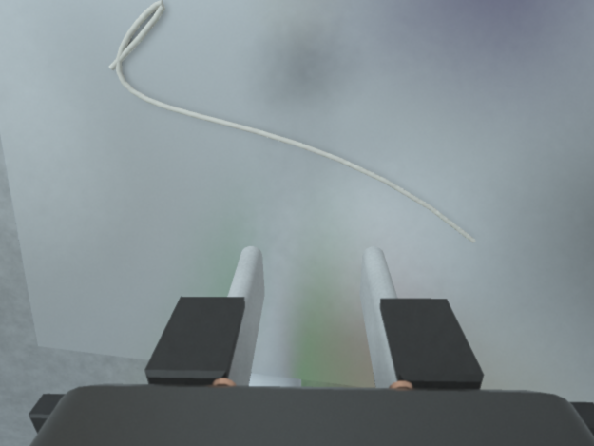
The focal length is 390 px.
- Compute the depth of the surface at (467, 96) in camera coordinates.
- 31.8cm
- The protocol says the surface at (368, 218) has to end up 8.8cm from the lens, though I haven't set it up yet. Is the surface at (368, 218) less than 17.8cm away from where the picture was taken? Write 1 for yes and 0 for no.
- 0
